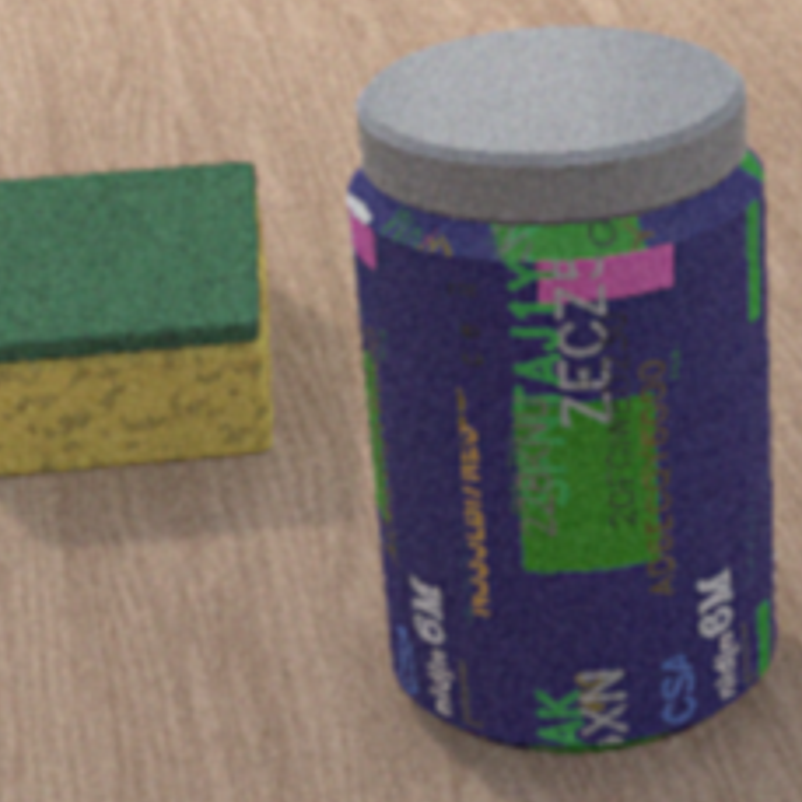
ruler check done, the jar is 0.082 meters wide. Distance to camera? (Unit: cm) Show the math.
Actual size ≈ 8.2 cm (from the question)
Opposite edges: (367, 394), (769, 384)
Size in the image = sqrt((769 - 367)^2 + (394 - 384)^2) = 402 px
Focal length ≈ 2990 px
Distance = focal length * actual size / size in the image = 2990 * 8.2 / 402 = 61.0 cm
